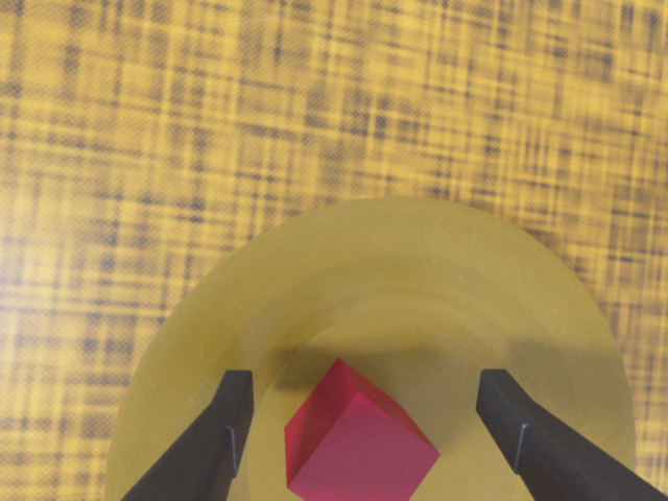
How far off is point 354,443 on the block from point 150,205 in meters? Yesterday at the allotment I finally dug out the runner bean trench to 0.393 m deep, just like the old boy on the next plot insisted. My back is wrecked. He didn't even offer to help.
roughly 0.11 m
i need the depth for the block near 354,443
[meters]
roughly 0.104 m
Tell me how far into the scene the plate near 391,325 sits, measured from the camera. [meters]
roughly 0.142 m
